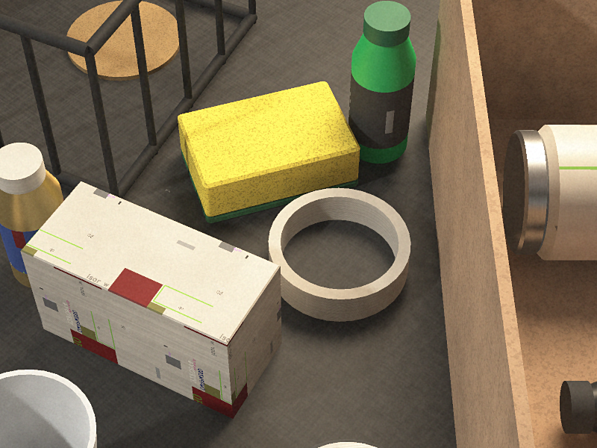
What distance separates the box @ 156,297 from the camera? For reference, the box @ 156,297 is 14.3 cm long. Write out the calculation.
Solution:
True size ~ 14.3 cm (from the question)
Edge pixels: (34, 236), (276, 351)
Apparent size = sqrt((276 - 34)**2 + (351 - 236)**2) = 268 px
Focal length ~ 1150 px
Distance = focal length * true size / apparent size = 1150 * 14.3 / 268 = 61.4 cm
